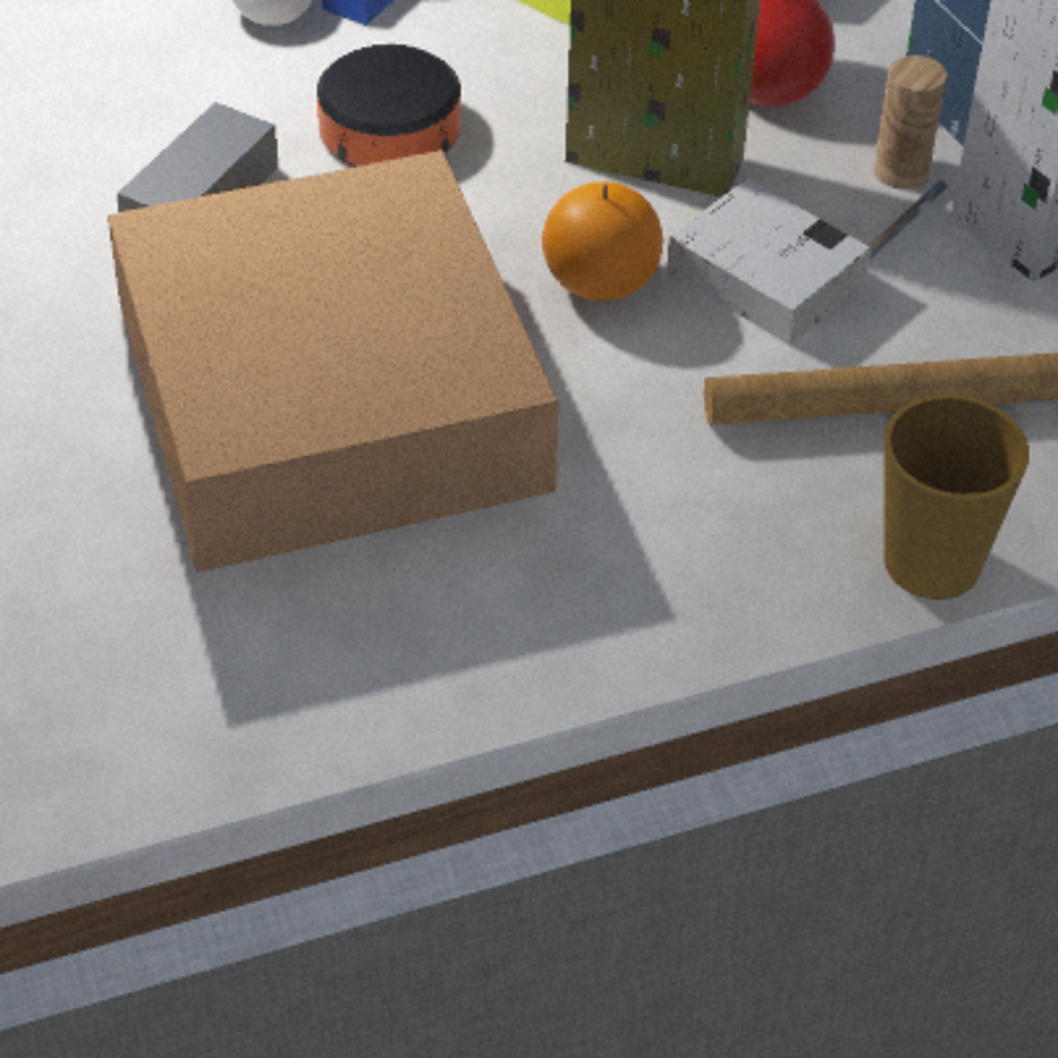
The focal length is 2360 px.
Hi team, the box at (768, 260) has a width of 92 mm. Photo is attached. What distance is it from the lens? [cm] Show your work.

Actual size ≈ 9.2 cm (from the question)
Edges: (697, 217), (839, 302)
Apparent size = sqrt((839 - 697)^2 + (302 - 217)^2) = 165 px
Distance = focal length * actual size / apparent size = 2360 * 9.2 / 165 = 131.6 cm
